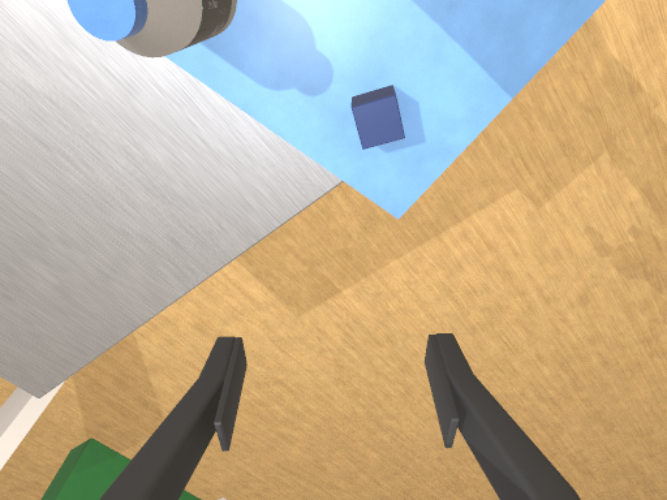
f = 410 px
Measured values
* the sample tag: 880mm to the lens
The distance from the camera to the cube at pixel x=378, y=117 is 303mm.
